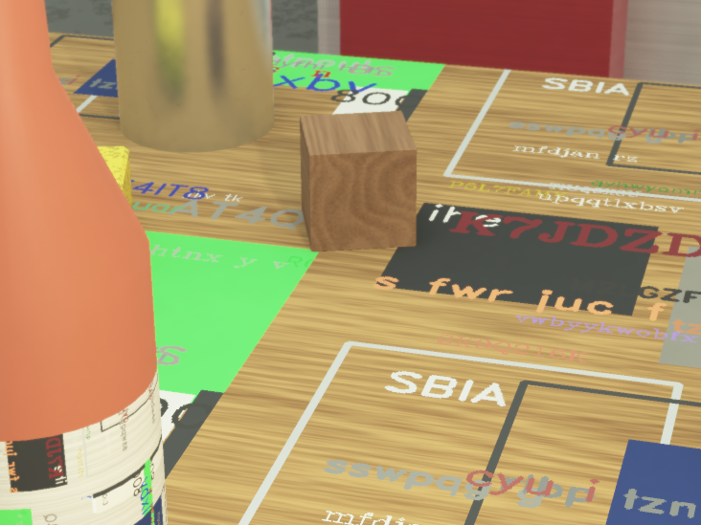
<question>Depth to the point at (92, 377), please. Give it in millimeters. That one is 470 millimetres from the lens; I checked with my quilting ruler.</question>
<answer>470 millimetres</answer>
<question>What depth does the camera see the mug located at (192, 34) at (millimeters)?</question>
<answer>1006 millimetres</answer>
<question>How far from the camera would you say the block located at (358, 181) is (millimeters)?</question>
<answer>902 millimetres</answer>
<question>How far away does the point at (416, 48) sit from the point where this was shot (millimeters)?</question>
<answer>2100 millimetres</answer>
